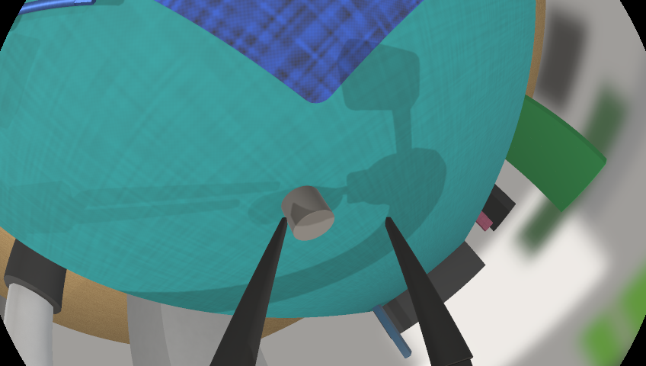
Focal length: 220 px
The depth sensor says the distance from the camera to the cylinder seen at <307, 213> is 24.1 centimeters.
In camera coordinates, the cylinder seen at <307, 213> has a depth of 24.1 centimeters.
